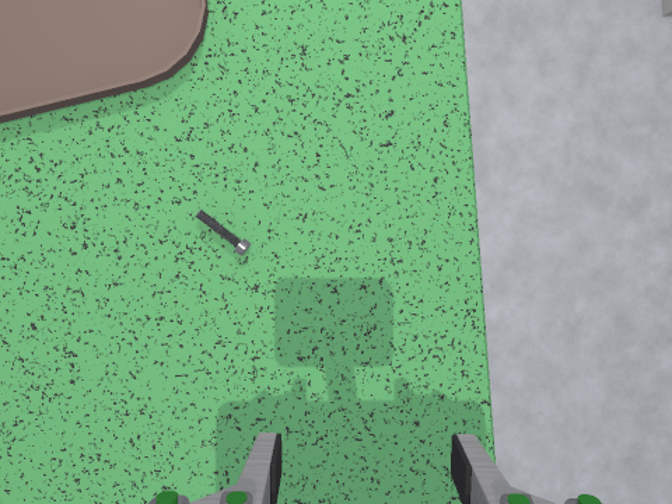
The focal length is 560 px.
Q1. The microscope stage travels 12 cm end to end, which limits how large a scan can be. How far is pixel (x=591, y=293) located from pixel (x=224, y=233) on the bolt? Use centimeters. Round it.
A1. 115

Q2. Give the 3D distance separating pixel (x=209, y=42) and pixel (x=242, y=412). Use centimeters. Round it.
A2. 22

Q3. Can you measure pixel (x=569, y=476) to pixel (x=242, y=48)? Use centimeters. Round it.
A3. 128

